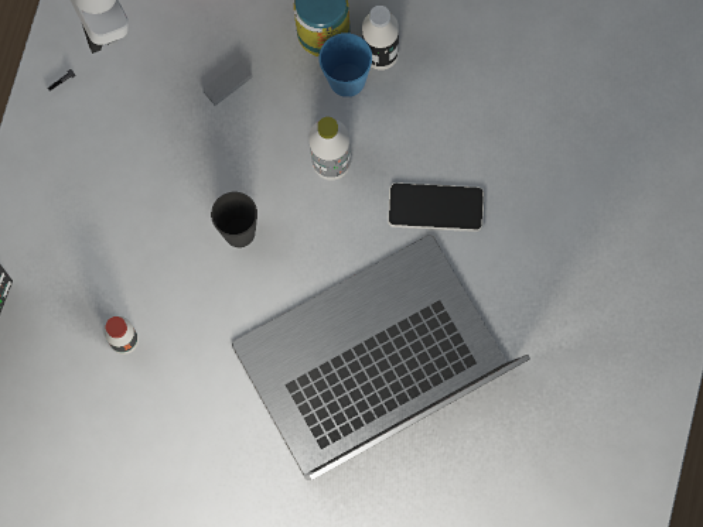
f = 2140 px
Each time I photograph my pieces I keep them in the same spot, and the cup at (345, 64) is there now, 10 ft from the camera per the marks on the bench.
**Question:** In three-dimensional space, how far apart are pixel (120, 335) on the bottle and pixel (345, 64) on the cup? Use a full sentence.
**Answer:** As the crow flies, pixel (120, 335) on the bottle to pixel (345, 64) on the cup is 1.7 ft.

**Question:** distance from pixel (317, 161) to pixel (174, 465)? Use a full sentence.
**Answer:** In the real scene, pixel (317, 161) and pixel (174, 465) are separated by 1.5 ft, point to point.

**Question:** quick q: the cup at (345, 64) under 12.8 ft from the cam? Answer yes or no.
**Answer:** yes

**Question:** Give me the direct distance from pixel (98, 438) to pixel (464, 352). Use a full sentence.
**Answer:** As the crow flies, pixel (98, 438) to pixel (464, 352) is 1.7 ft.

